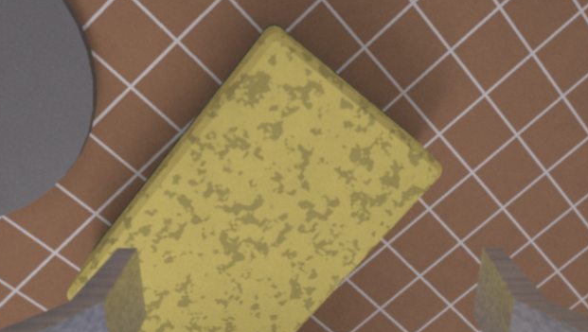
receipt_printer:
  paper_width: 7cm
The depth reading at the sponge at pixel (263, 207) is 15cm.
